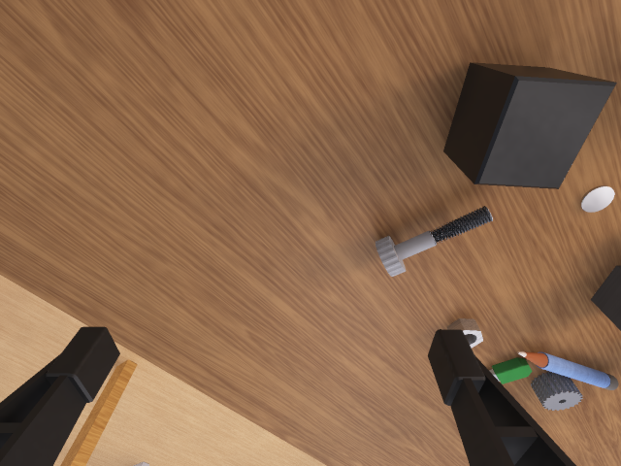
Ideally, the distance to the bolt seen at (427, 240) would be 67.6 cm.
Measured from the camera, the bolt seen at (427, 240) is 22.2 cm away.
